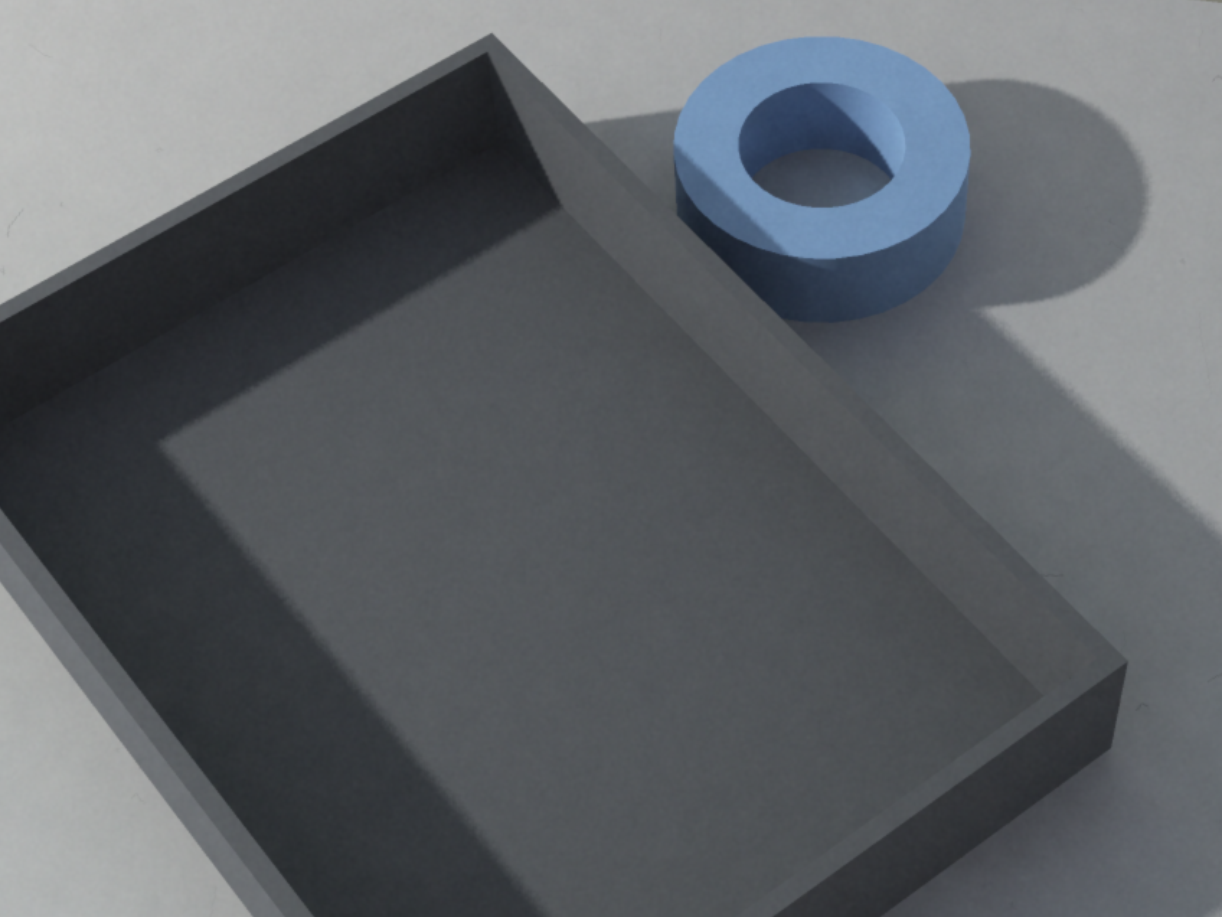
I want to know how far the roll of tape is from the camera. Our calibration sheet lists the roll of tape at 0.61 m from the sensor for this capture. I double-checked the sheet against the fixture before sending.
0.61 m.
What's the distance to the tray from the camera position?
~0.55 m.
